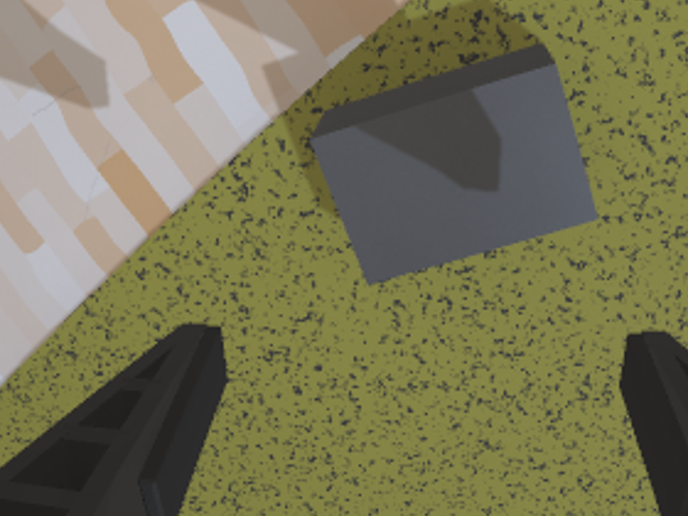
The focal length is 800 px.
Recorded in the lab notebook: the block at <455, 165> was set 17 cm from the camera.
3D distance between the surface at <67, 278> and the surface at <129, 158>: 4.5 cm.
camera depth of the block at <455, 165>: 17 cm.
